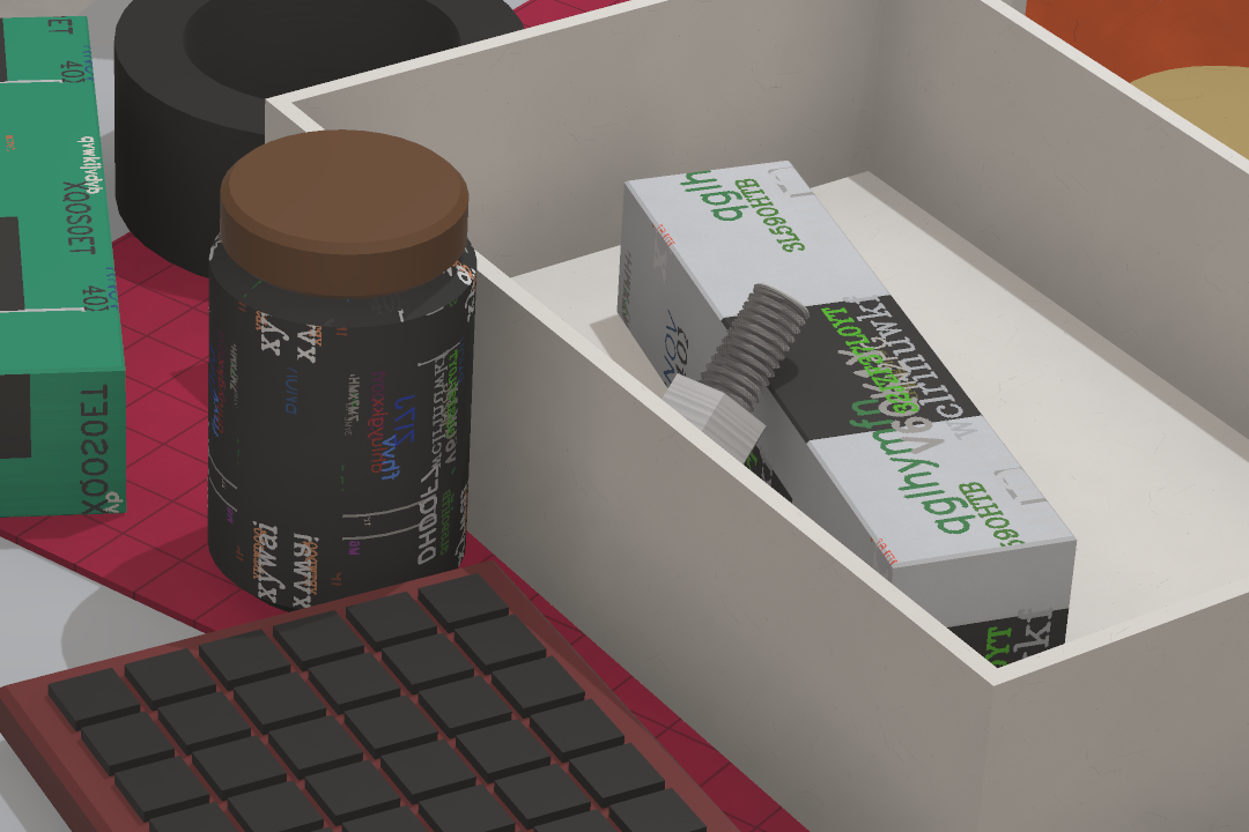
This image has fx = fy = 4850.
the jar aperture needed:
0.062 m
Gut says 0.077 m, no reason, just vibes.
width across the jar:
0.062 m
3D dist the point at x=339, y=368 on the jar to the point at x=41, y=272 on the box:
0.126 m
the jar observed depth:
1.124 m
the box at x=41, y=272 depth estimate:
1.219 m
